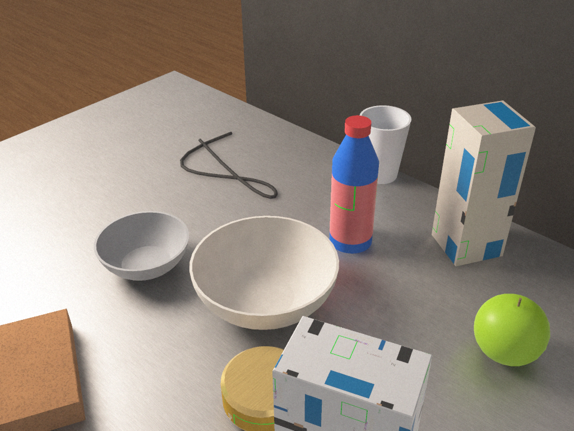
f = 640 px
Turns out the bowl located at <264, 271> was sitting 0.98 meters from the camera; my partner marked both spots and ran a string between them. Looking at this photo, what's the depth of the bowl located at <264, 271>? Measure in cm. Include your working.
Depth ≈ 98.0 cm (given)
So the depth is 98.0 cm.
